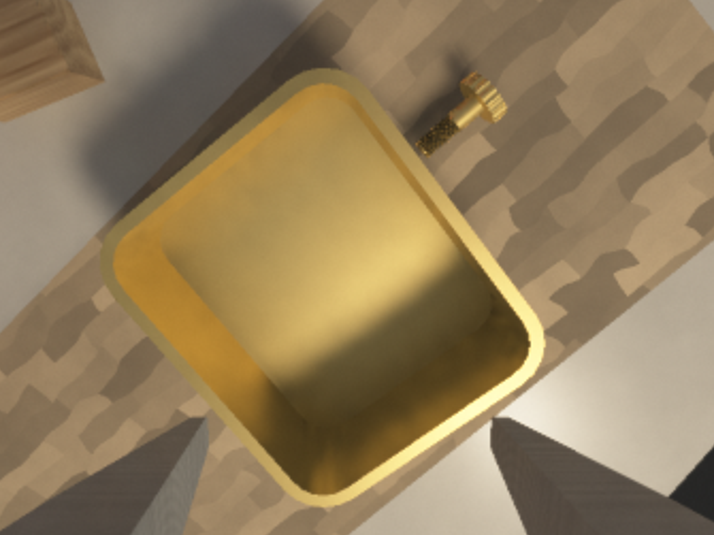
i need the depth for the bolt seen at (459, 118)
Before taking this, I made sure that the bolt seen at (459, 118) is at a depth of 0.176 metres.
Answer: 0.176 metres
